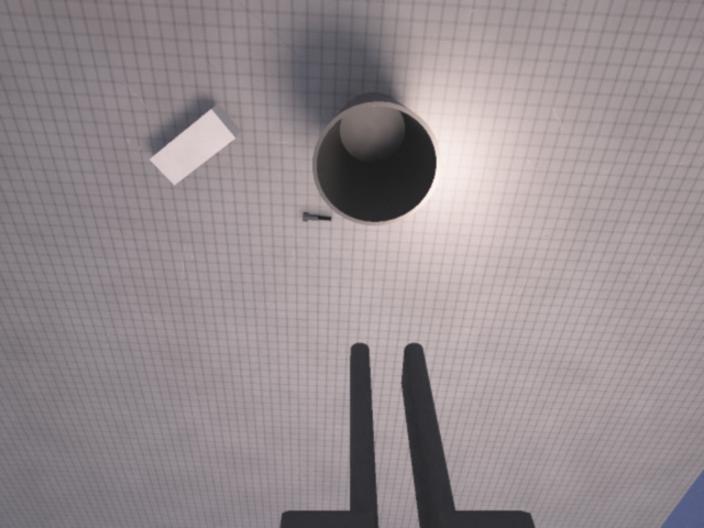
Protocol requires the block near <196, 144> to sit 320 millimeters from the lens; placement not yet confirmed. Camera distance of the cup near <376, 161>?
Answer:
415 millimeters
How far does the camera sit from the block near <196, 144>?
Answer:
391 millimeters
